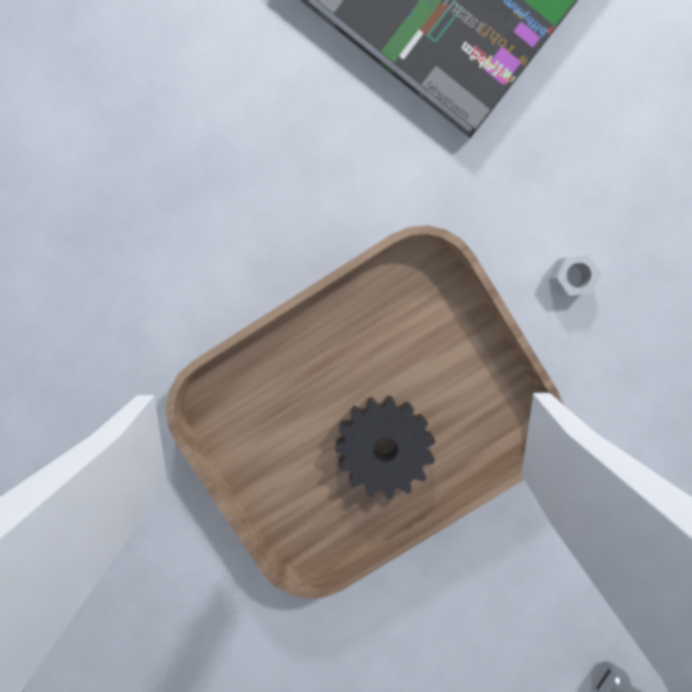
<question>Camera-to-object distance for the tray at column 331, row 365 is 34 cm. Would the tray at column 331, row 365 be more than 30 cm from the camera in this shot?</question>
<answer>Yes</answer>
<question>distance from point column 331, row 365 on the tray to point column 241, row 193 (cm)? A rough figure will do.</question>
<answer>It comes to 14 cm.</answer>
